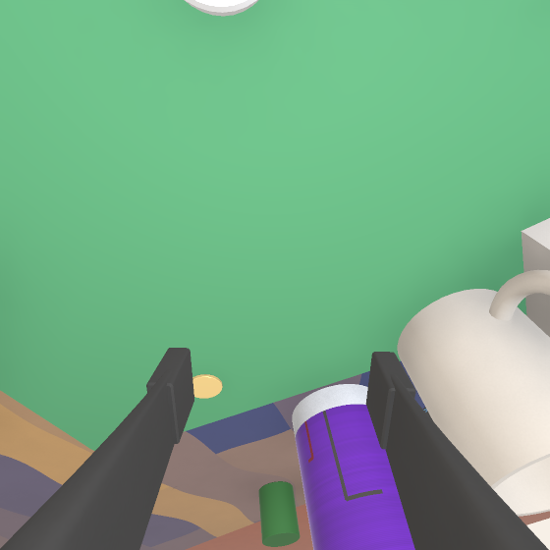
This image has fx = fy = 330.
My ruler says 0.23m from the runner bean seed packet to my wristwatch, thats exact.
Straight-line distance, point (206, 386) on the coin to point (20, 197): 0.134m.
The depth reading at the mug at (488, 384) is 0.142m.
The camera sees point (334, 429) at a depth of 0.197m.
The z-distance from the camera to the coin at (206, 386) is 0.2m.
